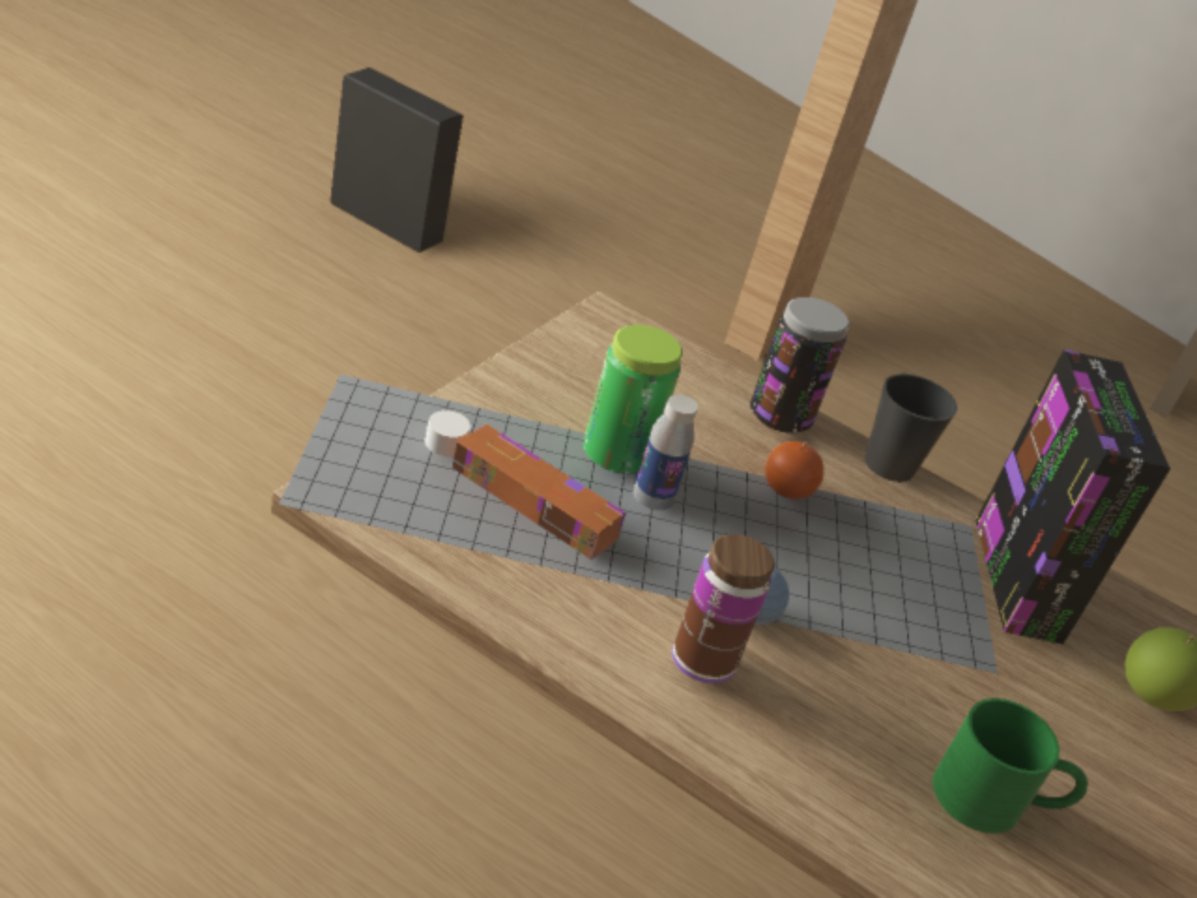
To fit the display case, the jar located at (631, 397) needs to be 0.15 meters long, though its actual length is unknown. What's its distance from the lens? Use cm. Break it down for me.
Real size ≈ 15.4 cm
Edge pixels: (607, 470), (655, 328)
Size in pixels = √((655 − 607)² + (470 − 328)²) = 150 px
Focal length ≈ 1350 px
Distance from the camera = focal length × real size ÷ size in pixels = 1350 × 15.4 ÷ 150 = 138.6 cm
